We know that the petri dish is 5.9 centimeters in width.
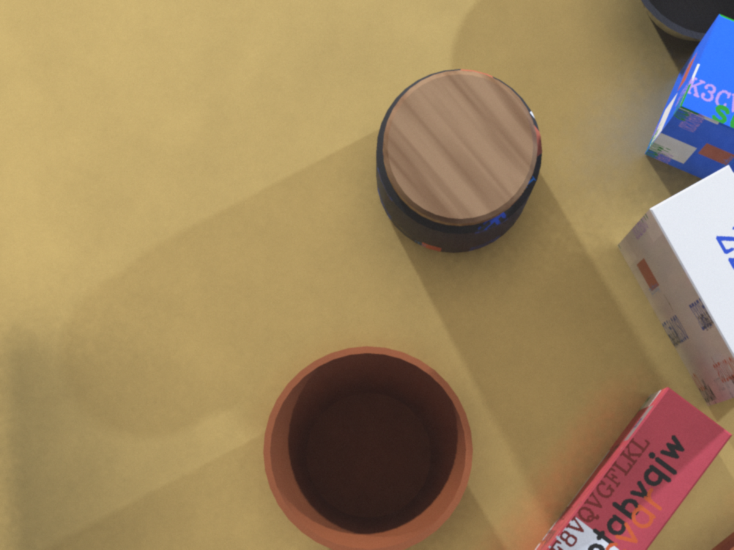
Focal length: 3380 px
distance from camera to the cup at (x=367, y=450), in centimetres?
approx. 158 centimeters
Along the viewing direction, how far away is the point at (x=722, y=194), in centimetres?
approx. 140 centimeters
